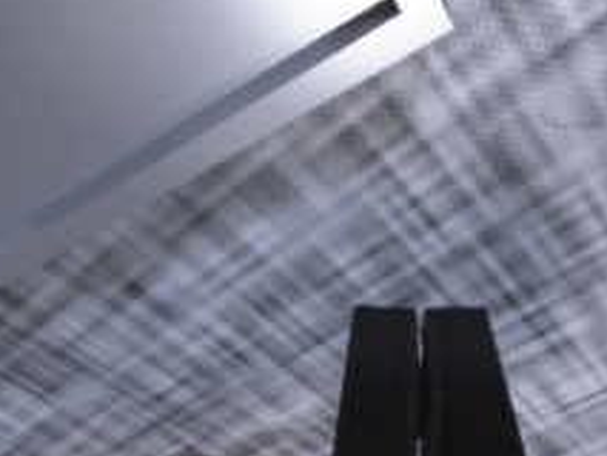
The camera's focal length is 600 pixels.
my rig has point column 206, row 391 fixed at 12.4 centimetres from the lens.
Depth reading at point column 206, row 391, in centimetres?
The answer is 12.4 centimetres.
